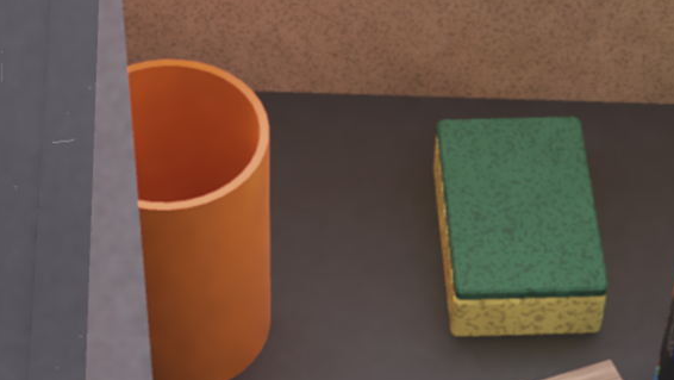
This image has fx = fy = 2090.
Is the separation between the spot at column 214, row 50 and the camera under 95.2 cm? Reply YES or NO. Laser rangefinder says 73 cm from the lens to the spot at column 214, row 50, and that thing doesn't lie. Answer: YES
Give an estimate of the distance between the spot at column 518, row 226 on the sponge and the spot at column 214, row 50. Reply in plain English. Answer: It comes to 13.1 cm.
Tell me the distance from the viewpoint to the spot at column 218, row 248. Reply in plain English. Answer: That's 61 cm.
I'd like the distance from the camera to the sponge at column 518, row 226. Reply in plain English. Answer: The depth is 67.3 cm.
